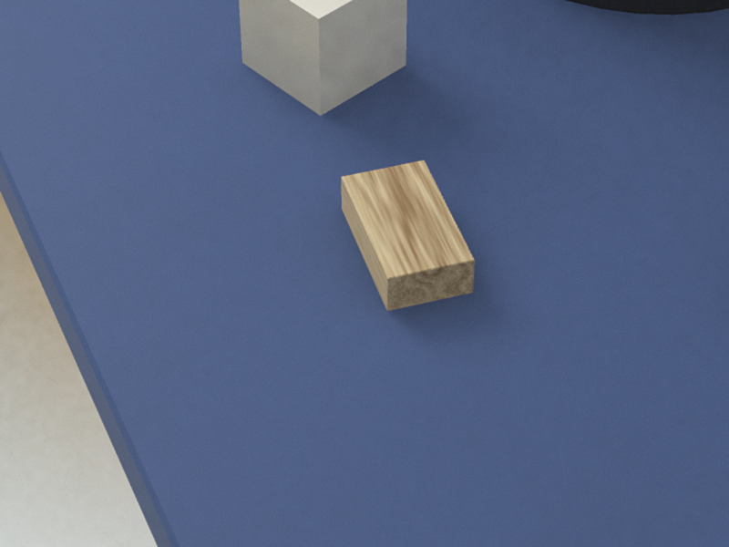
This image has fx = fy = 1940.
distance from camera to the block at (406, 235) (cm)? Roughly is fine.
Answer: around 76 cm
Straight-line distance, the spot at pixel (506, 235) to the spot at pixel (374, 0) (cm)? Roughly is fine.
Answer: around 12 cm
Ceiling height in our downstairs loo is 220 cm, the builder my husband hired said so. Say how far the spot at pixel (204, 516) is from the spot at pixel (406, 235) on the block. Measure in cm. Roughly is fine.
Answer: around 15 cm
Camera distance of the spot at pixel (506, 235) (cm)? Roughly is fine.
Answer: around 79 cm
